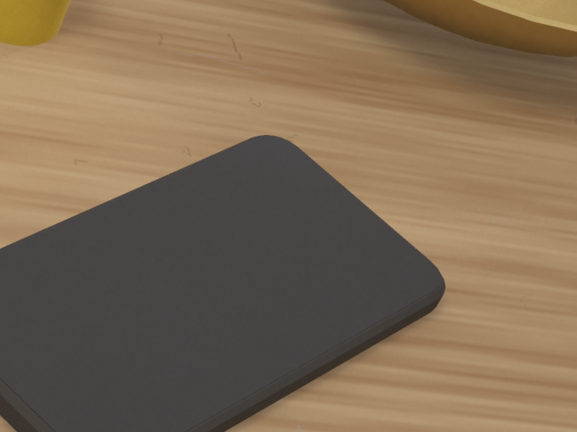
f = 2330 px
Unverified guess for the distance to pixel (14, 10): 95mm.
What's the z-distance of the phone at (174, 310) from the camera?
Estimated at 567mm.
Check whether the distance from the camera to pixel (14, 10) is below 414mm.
Nope
